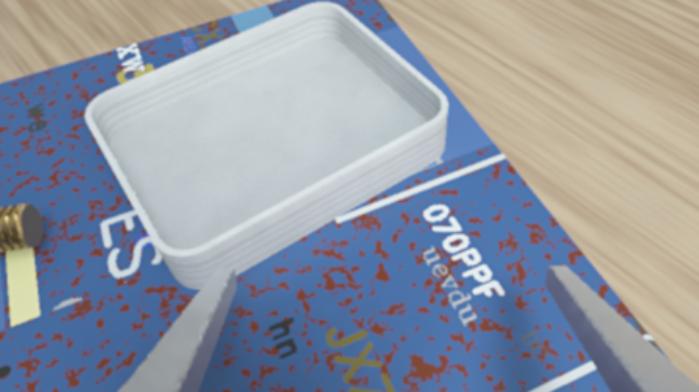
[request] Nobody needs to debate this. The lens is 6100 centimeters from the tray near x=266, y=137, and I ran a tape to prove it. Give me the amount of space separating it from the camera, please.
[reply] 6100 centimeters can't be right. It looks like about 23.9 centimeters.
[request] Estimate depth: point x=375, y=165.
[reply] Roughly 20.8 centimeters from the viewpoint.
